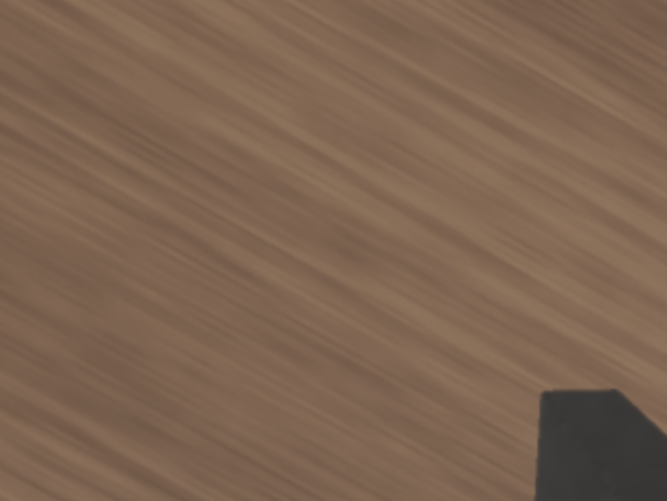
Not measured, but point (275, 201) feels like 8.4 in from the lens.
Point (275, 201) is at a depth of 8.8 in.
